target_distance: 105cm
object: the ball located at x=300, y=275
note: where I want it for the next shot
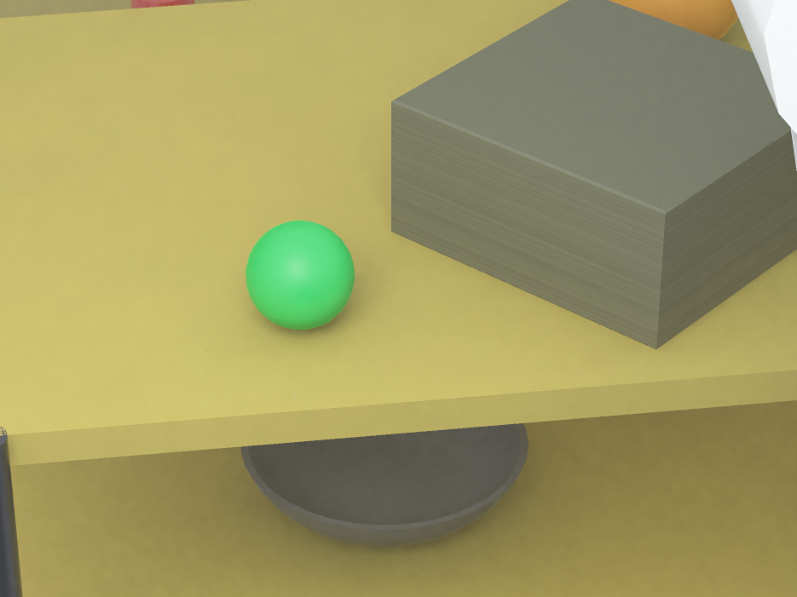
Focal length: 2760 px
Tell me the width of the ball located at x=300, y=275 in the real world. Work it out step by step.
Distance from the camera ≈ 99.2 cm
Edges: (245, 275), (354, 275)
Apparent size = 354 - 245 = 109 px
Actual size = distance from the camera · apparent size / focal length = 99.2 · 109 / 2760 = 3.9 cm
